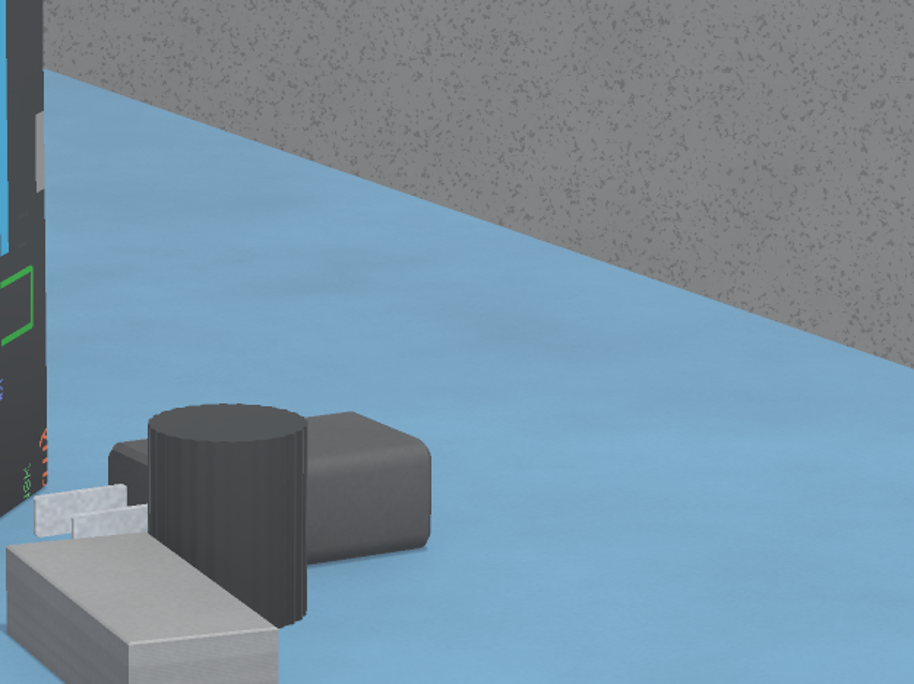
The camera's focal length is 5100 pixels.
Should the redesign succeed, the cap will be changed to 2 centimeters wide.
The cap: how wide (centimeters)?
2.3 centimeters
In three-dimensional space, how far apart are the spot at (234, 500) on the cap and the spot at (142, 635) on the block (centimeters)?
5 centimeters
